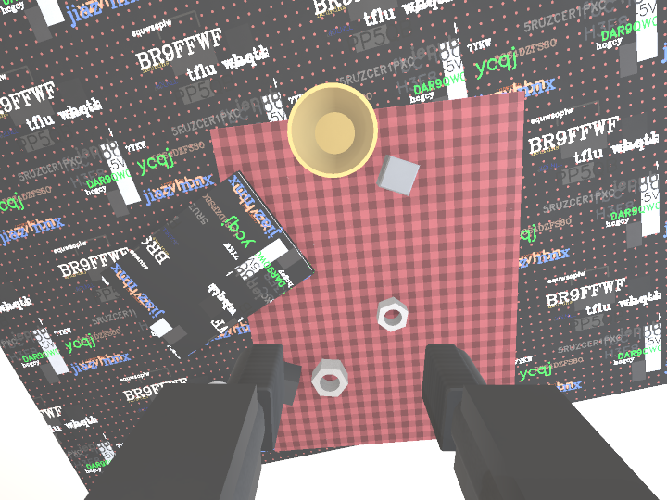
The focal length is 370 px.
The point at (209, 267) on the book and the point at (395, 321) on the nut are 220 millimetres apart.
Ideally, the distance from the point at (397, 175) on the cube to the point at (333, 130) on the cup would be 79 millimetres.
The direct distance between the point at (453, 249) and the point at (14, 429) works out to 2052 millimetres.
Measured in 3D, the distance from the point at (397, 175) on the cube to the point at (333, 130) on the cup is 81 millimetres.
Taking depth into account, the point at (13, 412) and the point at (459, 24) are 2102 millimetres apart.
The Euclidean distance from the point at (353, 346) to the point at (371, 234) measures 143 millimetres.
